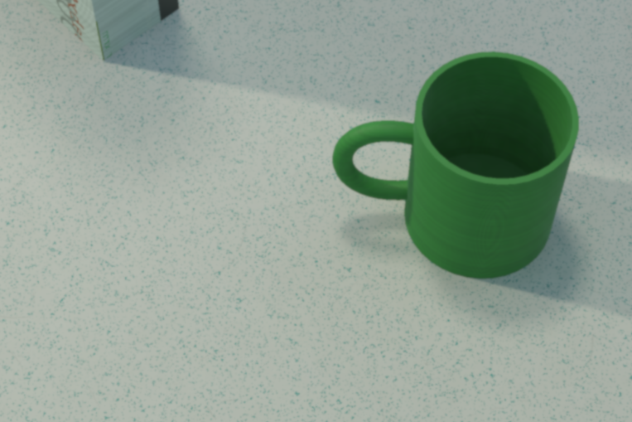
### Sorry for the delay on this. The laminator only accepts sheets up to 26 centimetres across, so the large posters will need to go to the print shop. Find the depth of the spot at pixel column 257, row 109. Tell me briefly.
Maybe 73.4 centimetres.

